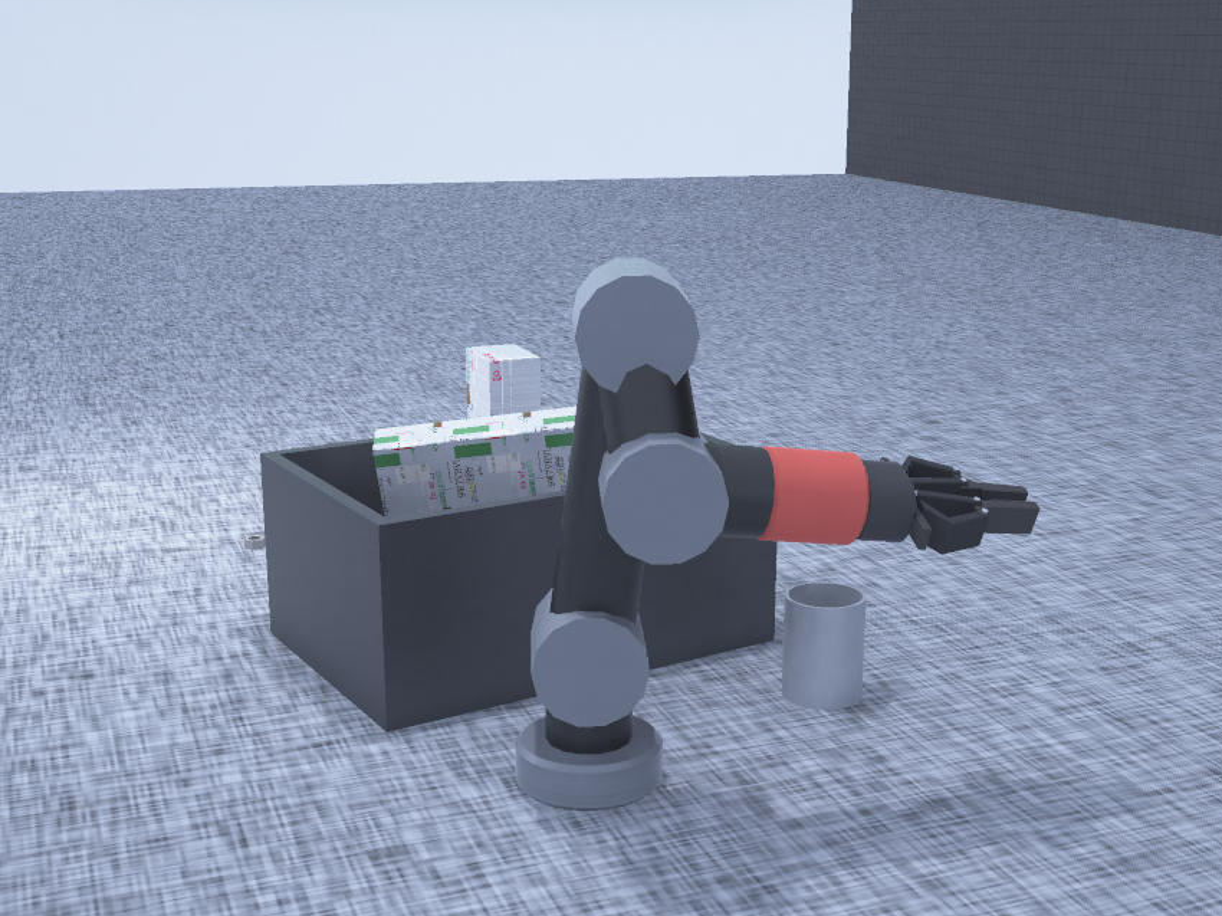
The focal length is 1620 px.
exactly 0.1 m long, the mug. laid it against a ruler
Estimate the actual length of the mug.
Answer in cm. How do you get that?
Physical span = 10.0 cm (given)
No estimate is needed, so the answer is 10.0 cm.
